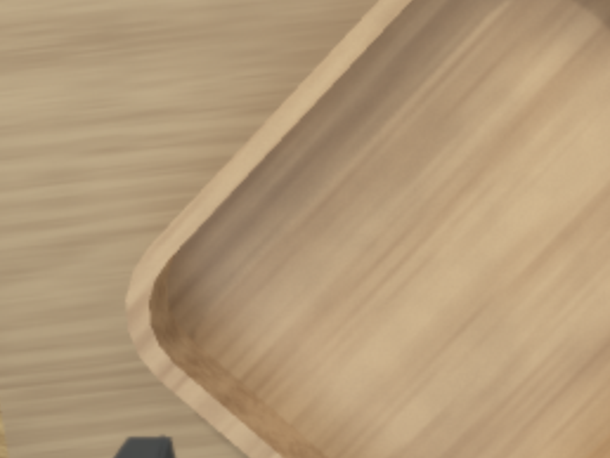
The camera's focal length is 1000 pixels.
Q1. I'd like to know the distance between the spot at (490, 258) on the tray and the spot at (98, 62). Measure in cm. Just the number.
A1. 14.7

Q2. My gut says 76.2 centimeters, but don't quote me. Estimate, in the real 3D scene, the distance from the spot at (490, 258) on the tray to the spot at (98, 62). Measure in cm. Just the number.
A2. 14.7

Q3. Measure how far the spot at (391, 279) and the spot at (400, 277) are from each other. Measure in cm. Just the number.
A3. 0.3

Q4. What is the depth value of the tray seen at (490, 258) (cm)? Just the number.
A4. 34

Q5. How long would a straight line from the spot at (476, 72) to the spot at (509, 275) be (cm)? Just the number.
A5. 7.1

